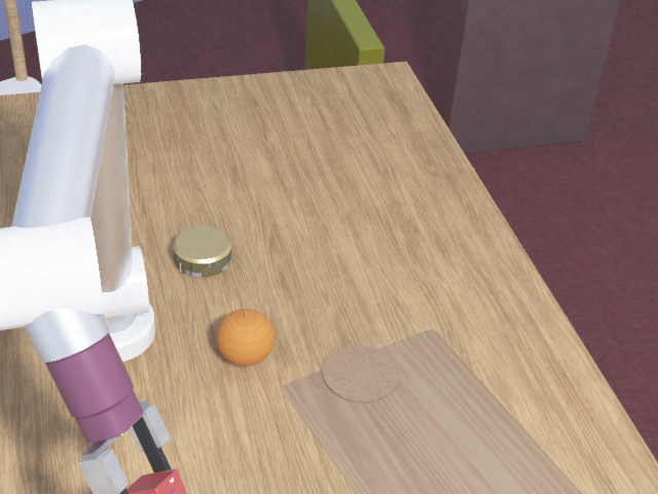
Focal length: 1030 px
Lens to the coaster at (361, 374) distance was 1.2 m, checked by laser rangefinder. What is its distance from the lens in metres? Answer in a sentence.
The camera is 1.2 m from the coaster at (361, 374).

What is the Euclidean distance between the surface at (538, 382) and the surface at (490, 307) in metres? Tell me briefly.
Straight line: 0.13 m.

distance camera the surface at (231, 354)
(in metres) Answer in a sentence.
The depth is 1.17 m.

